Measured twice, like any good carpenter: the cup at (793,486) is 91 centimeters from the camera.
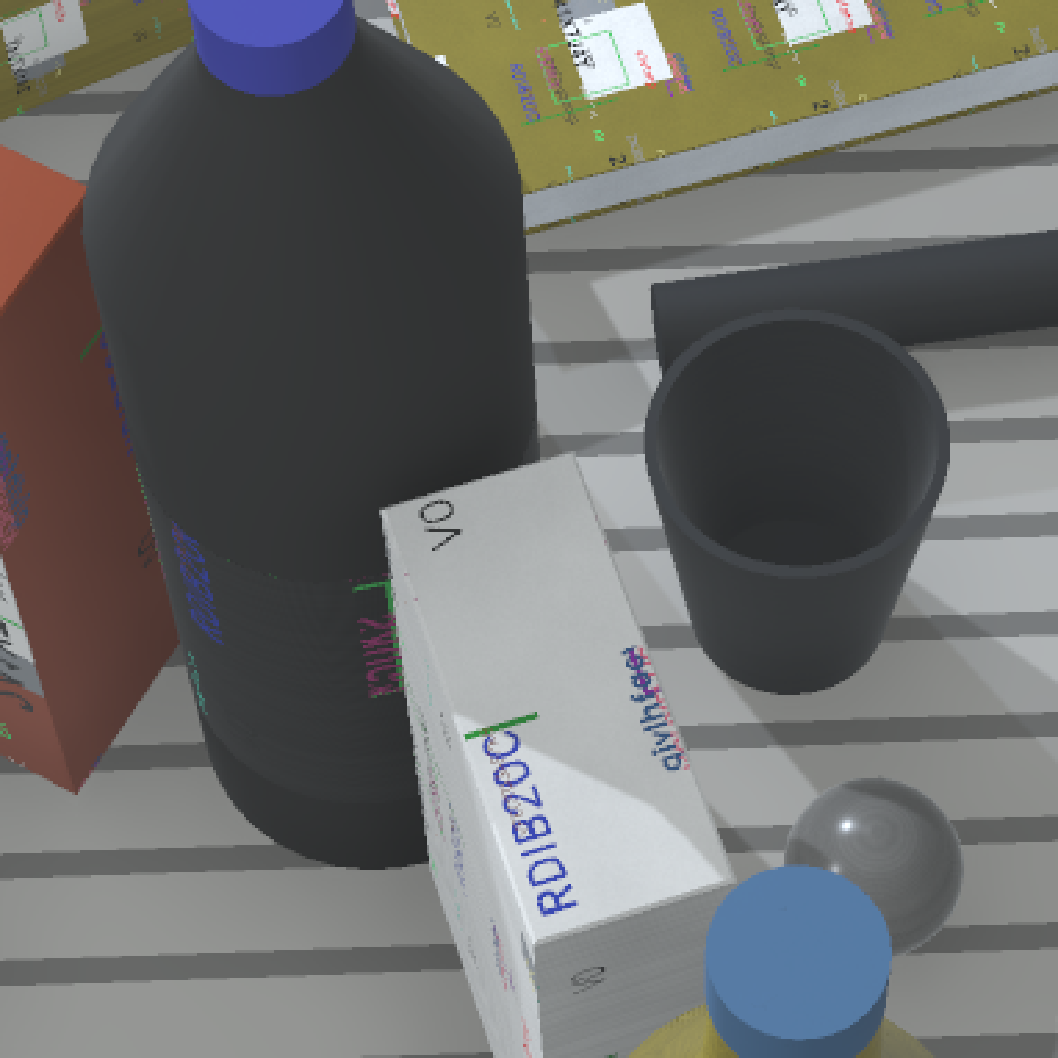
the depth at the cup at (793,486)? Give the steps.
Distance = 91.0 cm (as stated)
There's nothing to calculate: the depth is 91.0 cm.
